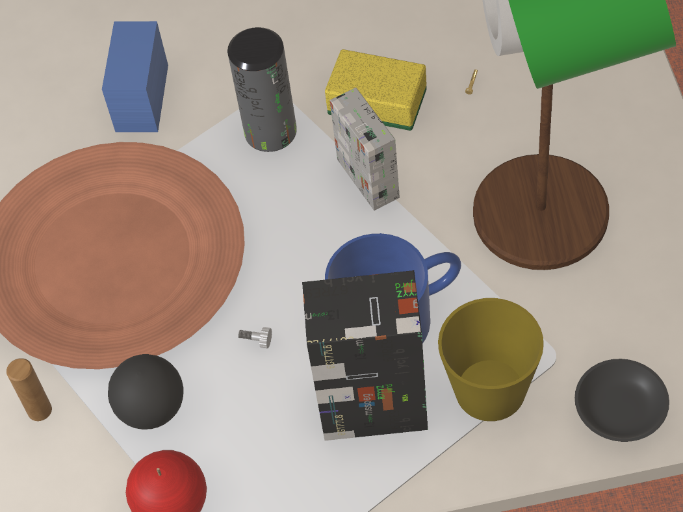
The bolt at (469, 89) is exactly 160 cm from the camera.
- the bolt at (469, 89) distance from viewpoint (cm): 160
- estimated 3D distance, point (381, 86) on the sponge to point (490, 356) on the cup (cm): 31
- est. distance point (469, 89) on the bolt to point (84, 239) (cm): 41
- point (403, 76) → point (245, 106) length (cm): 17
